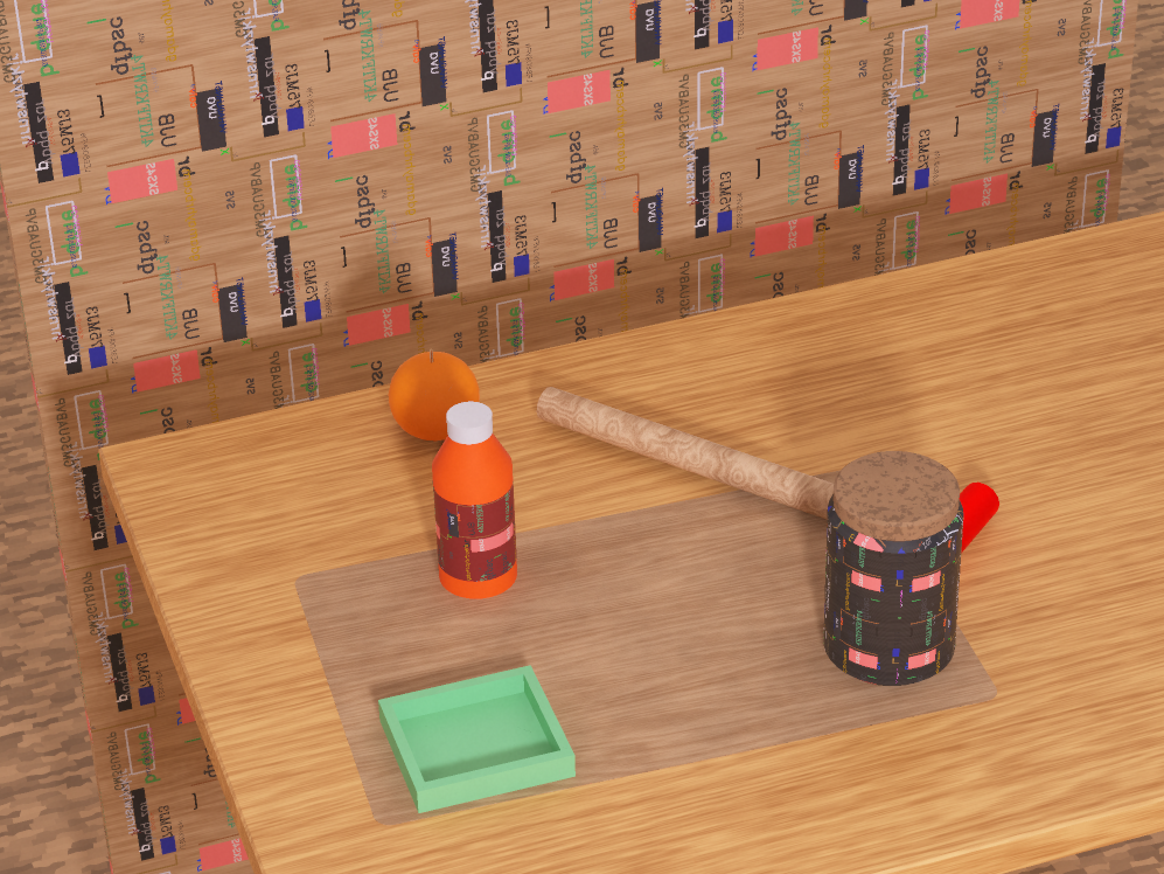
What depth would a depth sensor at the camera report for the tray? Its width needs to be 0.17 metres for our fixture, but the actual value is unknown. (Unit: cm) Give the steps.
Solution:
Real size ≈ 10.5 cm
Endpoints: (395, 757), (556, 719)
Size in pixels = √((556 - 395)² + (757 - 719)²) = 165 px
Focal length ≈ 3080 px
Distance from the camera = focal length · real size / size in pixels = 3080 · 10.5 / 165 = 196.0 cm
